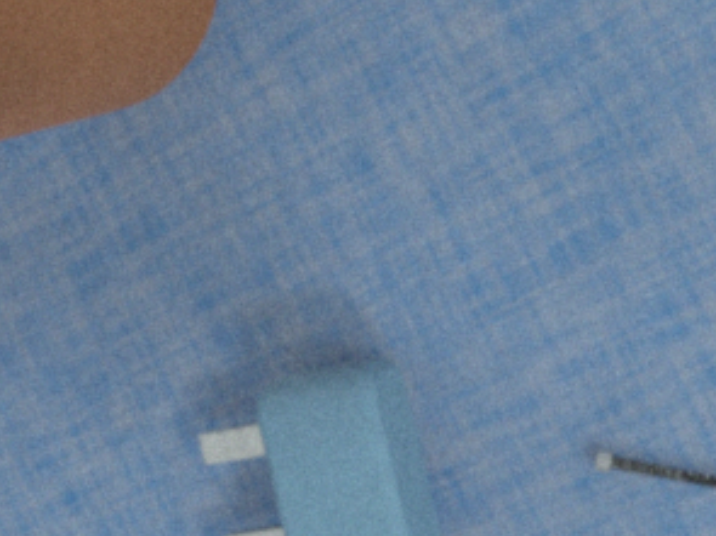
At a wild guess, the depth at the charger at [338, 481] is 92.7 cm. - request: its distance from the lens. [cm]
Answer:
23.7 cm
